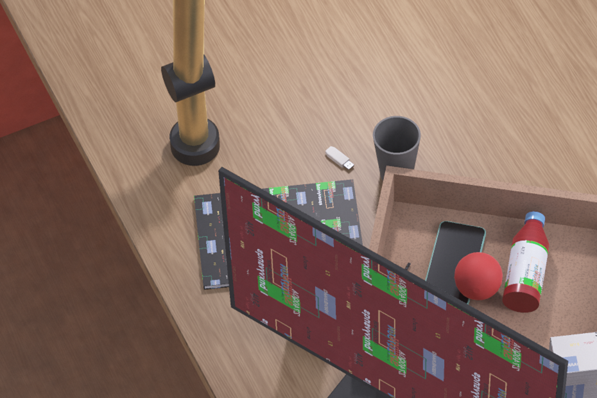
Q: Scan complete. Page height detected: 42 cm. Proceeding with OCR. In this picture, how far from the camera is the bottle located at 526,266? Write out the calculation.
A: Real size ≈ 5.4 cm
Opposite edges: (509, 259), (545, 265)
Size in the image = √((545 - 509)² + (265 - 259)²) = 36 px
Focal length ≈ 2670 px
Distance = focal length × real size / size in the image = 2670 × 5.4 / 36 = 400.5 cm
